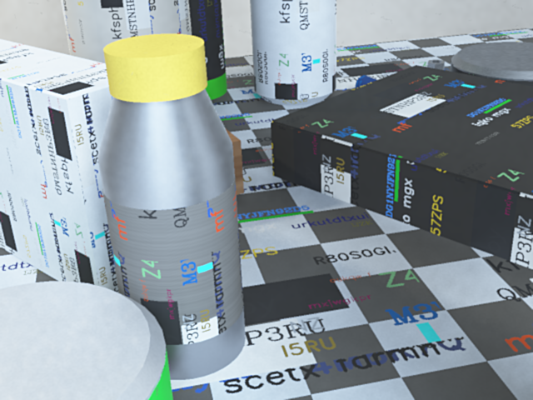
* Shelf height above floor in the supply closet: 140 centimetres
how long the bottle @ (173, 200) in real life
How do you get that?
Distance from the camera ~ 22.7 cm
Opposite edges: (147, 35), (198, 376)
Span in pixels = sqrt((198 - 147)**2 + (376 - 35)**2) = 345 px
Focal length ~ 690 px
Physical span = distance from the camera * span in pixels / focal length = 22.7 * 345 / 690 = 11.3 cm
